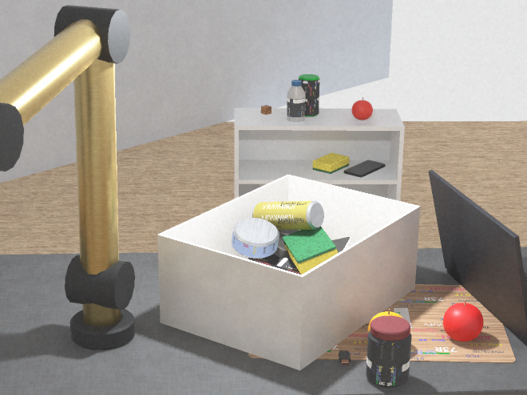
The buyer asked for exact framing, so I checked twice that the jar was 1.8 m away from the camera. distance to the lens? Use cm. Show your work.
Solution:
Depth = 180.0 cm (as stated)
There's nothing to calculate: the depth is 180.0 cm.
